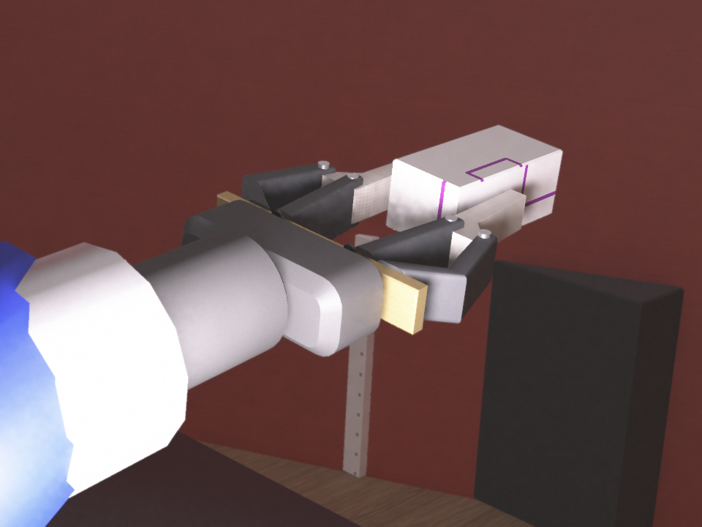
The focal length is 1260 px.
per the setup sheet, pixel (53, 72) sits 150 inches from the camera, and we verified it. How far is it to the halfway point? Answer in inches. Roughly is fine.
That comes to 75 inches.

